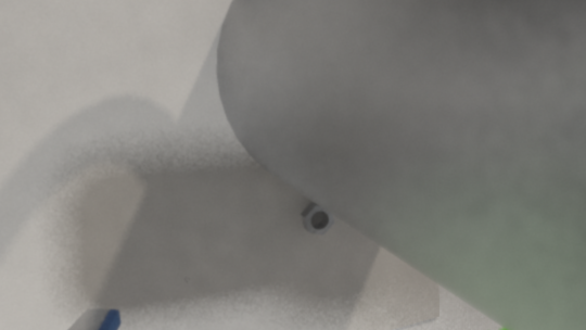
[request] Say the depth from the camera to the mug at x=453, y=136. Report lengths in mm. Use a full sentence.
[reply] The range from the camera to the mug at x=453, y=136 is 23 mm.
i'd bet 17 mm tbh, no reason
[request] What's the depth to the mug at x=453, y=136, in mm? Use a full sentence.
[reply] Relative to the camera, the mug at x=453, y=136 sits at a depth of 23 mm.
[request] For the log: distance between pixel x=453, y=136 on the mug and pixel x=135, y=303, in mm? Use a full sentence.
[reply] The direct distance between pixel x=453, y=136 on the mug and pixel x=135, y=303 works out to 122 mm.
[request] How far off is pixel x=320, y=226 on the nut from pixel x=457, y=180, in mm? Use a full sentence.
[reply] Pixel x=320, y=226 on the nut and pixel x=457, y=180 are 109 mm apart.
